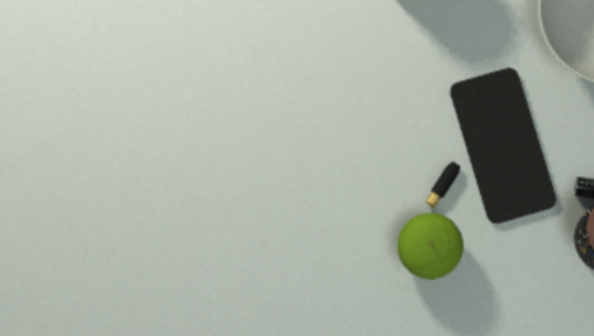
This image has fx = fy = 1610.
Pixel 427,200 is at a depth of 5 ft.
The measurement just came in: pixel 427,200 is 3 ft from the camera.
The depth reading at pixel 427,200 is 3 ft.
